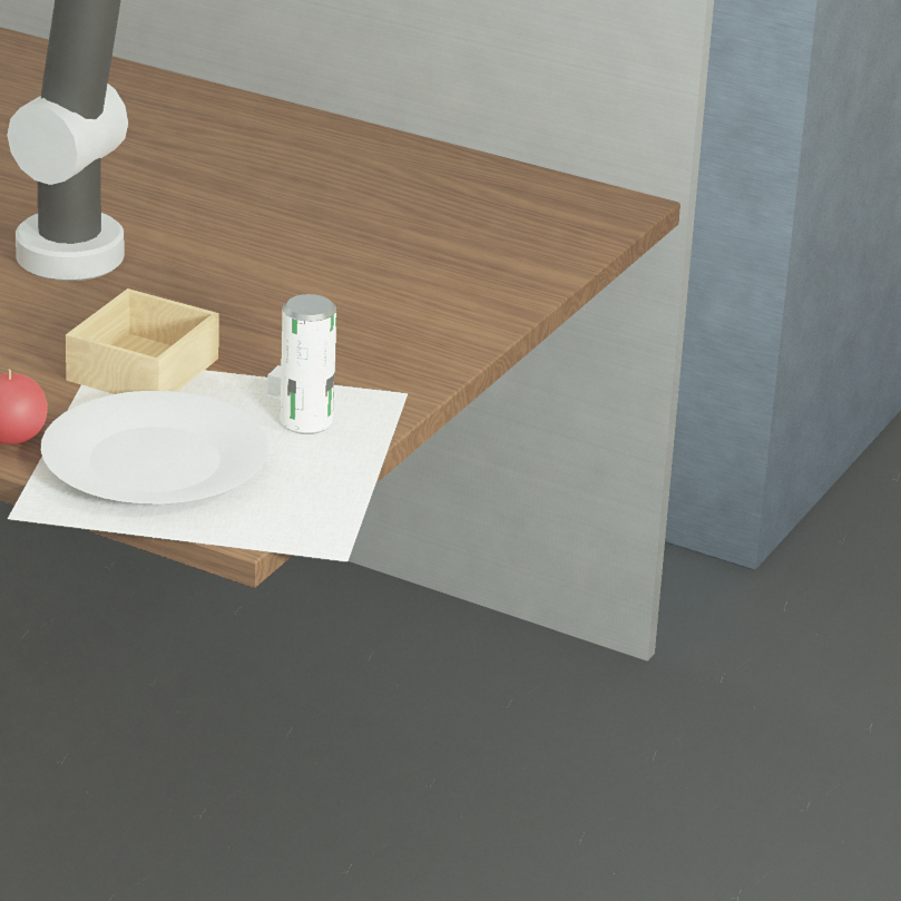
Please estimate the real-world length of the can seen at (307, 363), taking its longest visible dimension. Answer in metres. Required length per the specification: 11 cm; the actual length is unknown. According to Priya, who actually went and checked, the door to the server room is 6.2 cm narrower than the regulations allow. It's about 0.14 m long.
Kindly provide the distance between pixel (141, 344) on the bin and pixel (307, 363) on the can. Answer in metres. Roughly 0.26 m in a straight line.
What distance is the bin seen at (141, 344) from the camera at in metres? Roughly 3.28 m from the viewpoint.
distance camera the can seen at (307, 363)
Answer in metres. About 3.08 m.
